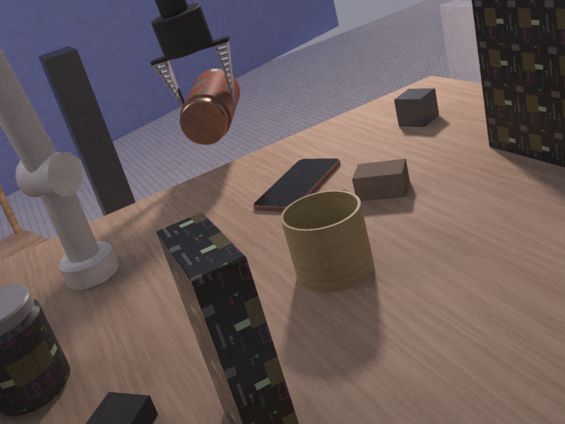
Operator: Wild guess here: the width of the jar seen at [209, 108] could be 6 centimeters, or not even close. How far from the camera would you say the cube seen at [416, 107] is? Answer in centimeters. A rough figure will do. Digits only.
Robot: 95
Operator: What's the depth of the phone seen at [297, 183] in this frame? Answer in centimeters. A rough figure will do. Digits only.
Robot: 88
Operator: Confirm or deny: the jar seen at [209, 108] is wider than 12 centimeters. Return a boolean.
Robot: false
